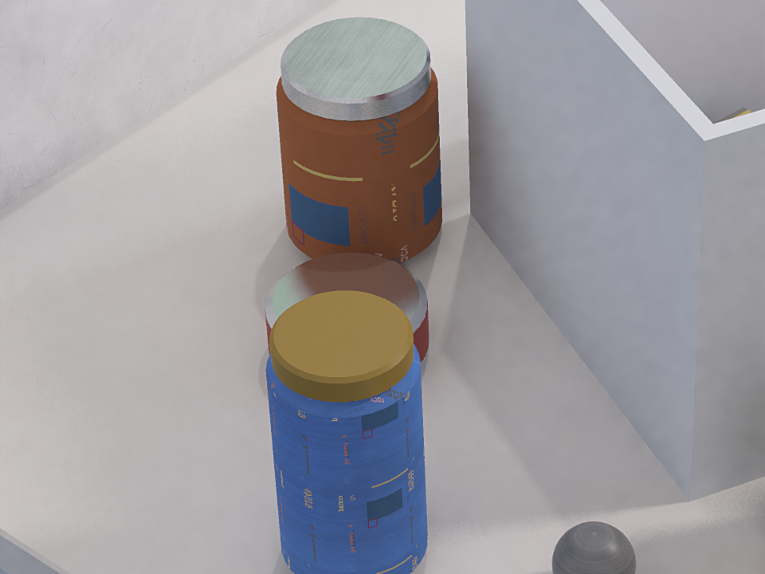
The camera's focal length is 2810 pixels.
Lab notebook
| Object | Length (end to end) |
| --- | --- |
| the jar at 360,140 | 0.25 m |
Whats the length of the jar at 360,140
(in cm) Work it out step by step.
Actual size = 25.0 cm (given)
There's nothing to calculate: the length is 25.0 cm.
